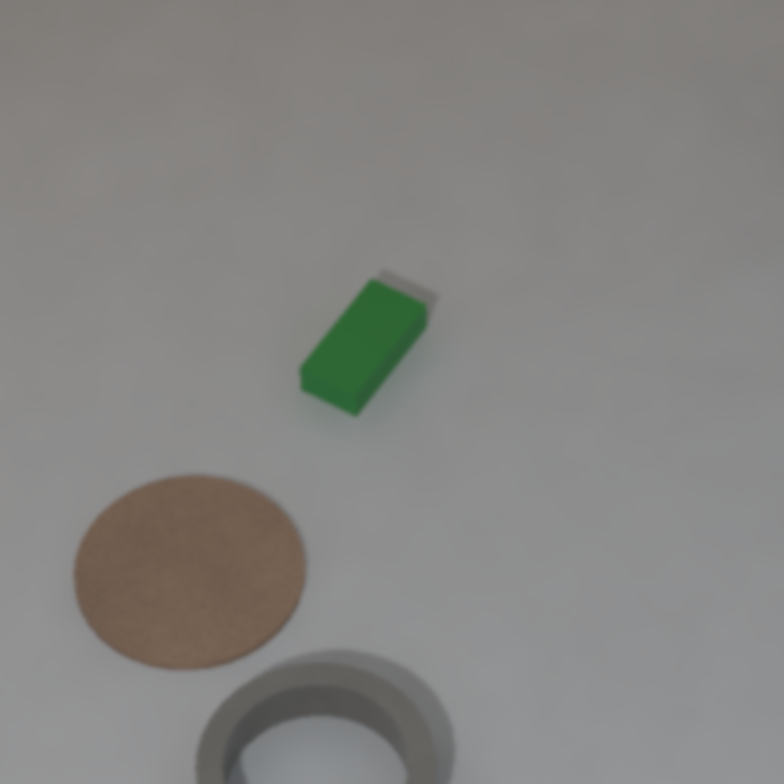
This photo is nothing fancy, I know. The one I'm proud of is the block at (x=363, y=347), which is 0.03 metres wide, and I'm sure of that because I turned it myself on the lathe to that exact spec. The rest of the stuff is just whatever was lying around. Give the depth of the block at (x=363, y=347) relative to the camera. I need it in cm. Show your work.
Physical size = 3.0 cm (your figure)
Opposite edges: (335, 324), (393, 370)
Apparent size = √((393 - 335)² + (370 - 324)²) = 74 px
Focal length ≈ 3880 px
Distance = focal length · physical size / apparent size = 3880 · 3.0 / 74 = 157.3 cm
